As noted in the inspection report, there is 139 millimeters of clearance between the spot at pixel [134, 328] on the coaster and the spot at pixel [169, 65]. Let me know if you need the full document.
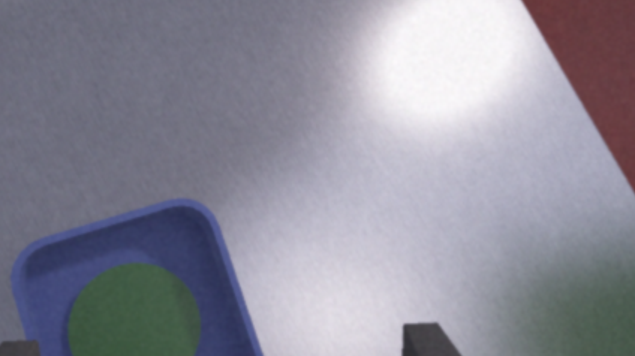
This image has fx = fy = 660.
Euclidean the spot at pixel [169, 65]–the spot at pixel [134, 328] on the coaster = 139 millimeters
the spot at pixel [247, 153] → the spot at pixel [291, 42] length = 71 millimeters
